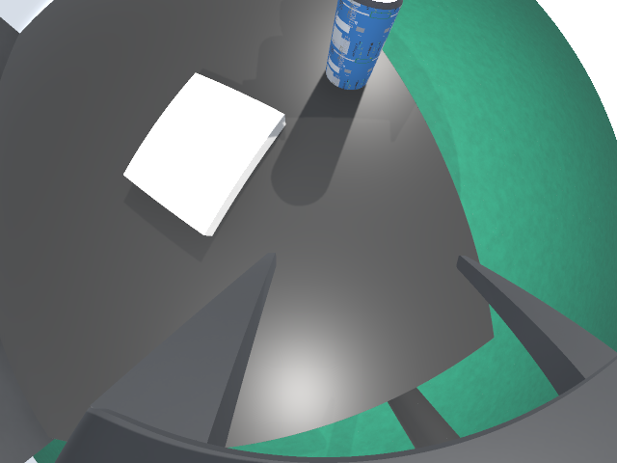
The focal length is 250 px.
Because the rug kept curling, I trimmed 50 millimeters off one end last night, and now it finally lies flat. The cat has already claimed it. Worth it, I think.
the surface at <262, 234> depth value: 251 millimeters
